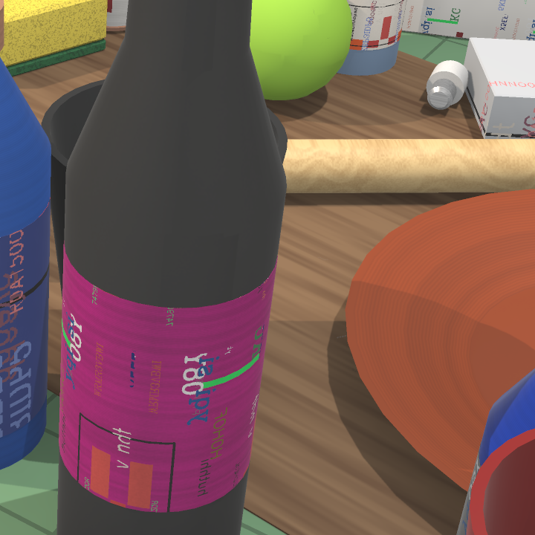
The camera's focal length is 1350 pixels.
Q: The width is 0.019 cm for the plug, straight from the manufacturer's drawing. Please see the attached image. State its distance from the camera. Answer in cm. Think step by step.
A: 0.019 cm can't be right, so I'll go by the picture.
True size: about 1.9 cm
Opposite edges: (430, 77), (463, 93)
Apparent size = sqrt((463 - 430)^2 + (93 - 77)^2) = 37 px
Distance from the camera = focal length * true size / apparent size = 1350 * 1.9 / 37 = 69.3 cm
